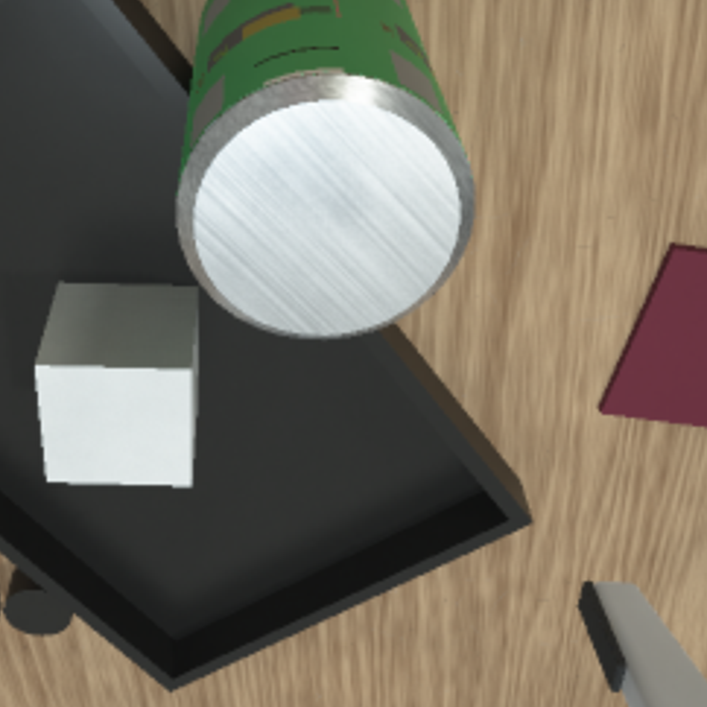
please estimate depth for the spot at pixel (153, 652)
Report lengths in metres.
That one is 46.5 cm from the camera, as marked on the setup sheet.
0.465 metres
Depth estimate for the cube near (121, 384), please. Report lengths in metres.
0.334 metres
